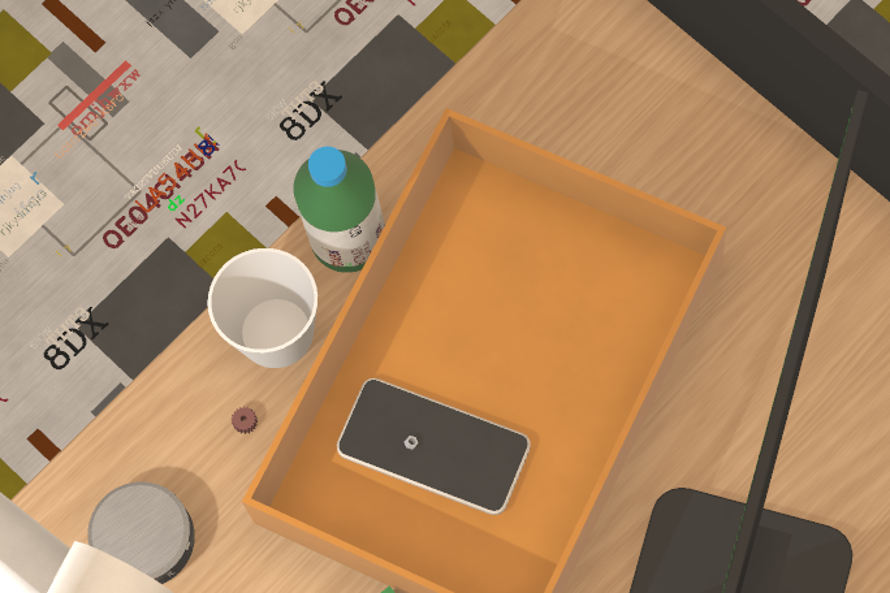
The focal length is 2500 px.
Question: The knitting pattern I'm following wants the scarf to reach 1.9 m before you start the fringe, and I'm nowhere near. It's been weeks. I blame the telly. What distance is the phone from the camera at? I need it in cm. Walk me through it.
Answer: Real size ≈ 15.2 cm
Opposite edges: (351, 414), (517, 478)
Size in pixels = √((517 - 351)² + (478 - 414)²) = 178 px
Depth = focal length × real size / size in pixels = 2500 × 15.2 / 178 = 213.5 cm
